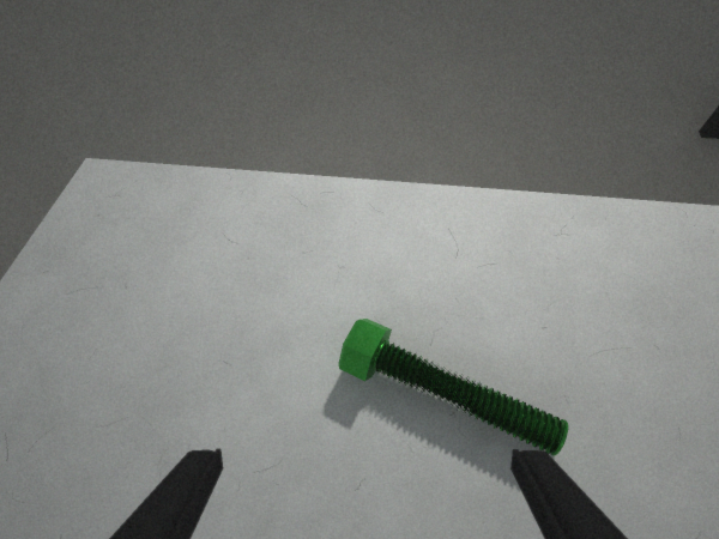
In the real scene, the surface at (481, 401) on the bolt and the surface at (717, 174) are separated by 1819 millimetres, point to point.
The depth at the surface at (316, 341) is 264 millimetres.
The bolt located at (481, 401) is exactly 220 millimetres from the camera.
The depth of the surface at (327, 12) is 2290 millimetres.
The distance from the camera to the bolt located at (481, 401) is 220 millimetres.
